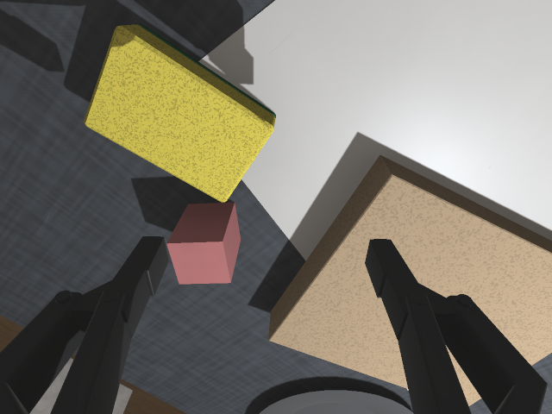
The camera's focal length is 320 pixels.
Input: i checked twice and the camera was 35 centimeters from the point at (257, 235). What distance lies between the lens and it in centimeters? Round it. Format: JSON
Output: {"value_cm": 35}
